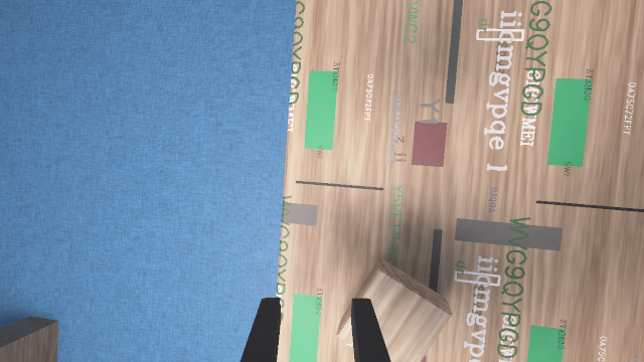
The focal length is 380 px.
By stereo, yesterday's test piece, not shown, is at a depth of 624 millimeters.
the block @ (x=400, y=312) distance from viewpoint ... 223 millimeters
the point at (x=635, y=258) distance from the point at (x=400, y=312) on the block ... 145 millimeters
